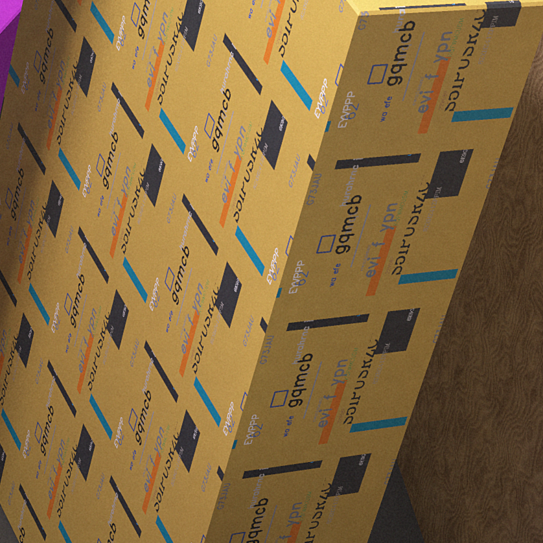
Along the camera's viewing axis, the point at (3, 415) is 92.6 cm out.
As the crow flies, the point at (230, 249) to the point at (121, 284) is 8 cm.
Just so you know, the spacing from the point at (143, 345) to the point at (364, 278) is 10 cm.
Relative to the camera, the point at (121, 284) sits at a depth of 82 cm.
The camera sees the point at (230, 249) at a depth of 74.9 cm.
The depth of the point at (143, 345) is 80.9 cm.
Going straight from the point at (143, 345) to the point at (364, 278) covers 10 cm.
